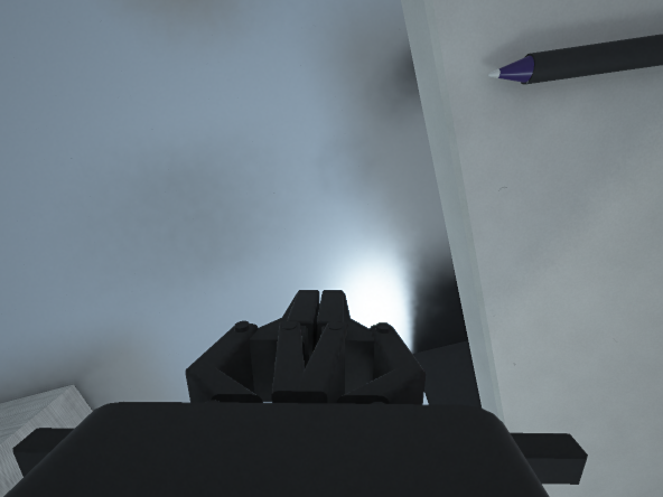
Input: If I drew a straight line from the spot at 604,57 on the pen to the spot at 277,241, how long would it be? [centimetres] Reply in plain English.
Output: That's roughly 72.9 centimetres.
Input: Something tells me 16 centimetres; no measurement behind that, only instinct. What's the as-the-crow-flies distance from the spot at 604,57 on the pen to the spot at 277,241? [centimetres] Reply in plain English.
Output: Roughly 72.9 centimetres in a straight line.
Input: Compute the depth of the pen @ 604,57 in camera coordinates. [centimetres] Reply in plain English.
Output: The pen @ 604,57 sits about 8.4 centimetres away.
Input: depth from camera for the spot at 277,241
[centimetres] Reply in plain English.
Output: Close to 77.4 centimetres.
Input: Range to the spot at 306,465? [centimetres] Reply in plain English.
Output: 4.3 centimetres or so.
